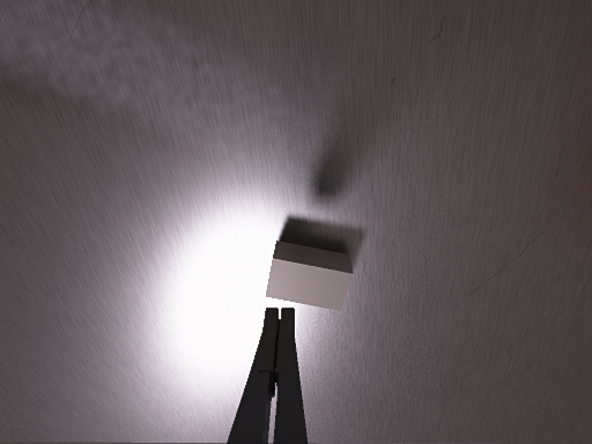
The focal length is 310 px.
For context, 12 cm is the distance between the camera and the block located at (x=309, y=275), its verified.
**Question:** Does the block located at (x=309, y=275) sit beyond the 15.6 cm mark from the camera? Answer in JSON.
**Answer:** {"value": false}

